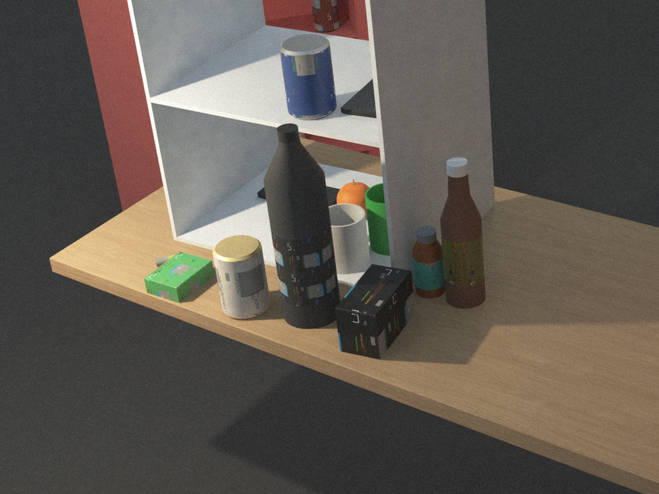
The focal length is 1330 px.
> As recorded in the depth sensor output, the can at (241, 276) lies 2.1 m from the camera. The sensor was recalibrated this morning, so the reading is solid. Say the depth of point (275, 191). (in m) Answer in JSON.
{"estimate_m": 1.98}
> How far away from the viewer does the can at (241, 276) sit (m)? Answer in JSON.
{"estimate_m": 2.1}
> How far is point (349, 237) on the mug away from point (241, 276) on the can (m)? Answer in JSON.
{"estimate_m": 0.2}
